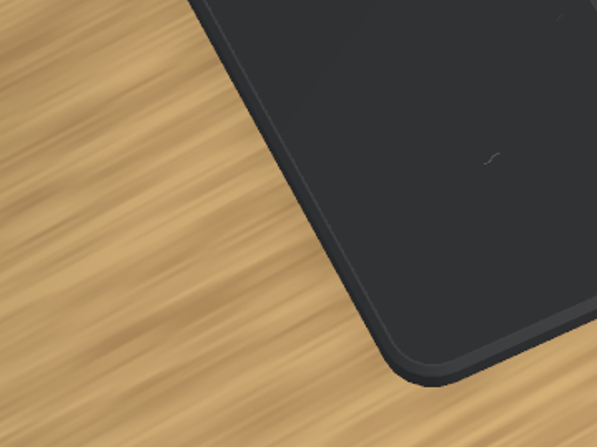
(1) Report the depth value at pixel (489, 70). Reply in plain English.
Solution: Approximately 773 millimeters.
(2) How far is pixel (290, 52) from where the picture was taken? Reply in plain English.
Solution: The depth is 775 millimeters.
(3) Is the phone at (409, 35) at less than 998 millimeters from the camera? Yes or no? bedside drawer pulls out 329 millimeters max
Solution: yes
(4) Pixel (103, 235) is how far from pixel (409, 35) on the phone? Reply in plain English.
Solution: That's roughly 76 millimeters.
